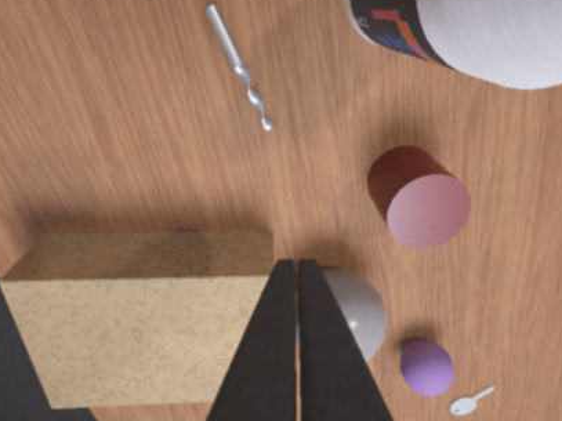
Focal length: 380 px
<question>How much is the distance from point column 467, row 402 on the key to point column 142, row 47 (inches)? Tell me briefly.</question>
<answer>It's about 16.2 in.</answer>
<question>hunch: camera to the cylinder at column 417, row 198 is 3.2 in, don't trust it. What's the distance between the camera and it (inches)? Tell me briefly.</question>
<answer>8.1 in or so.</answer>
